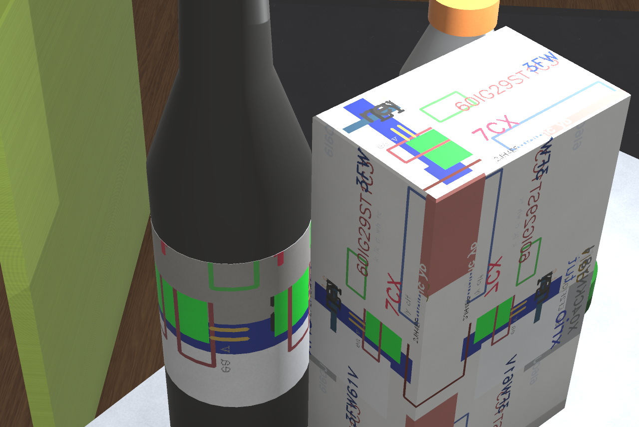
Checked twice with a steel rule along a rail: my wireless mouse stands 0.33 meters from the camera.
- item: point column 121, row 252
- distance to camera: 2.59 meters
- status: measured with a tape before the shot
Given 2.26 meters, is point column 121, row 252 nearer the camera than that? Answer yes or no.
No
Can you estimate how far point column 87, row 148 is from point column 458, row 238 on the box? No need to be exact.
1.9 meters
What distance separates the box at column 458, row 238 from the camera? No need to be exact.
0.4 meters
